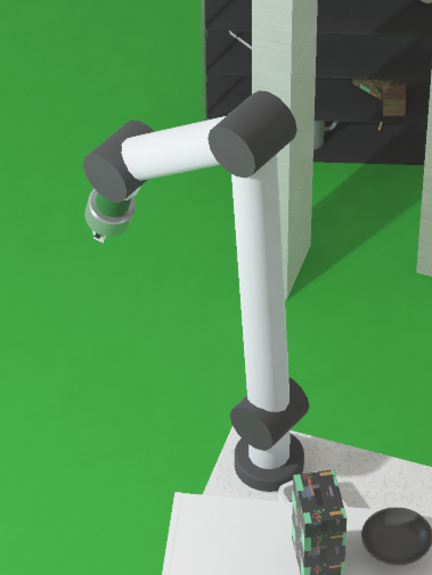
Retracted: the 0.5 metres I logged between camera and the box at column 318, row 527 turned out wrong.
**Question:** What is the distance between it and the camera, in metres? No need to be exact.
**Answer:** 3.9 metres.

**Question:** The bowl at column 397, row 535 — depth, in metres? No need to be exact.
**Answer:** 4 metres.

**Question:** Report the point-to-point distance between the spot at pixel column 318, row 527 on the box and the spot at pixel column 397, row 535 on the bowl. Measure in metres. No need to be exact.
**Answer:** 0.2 metres.

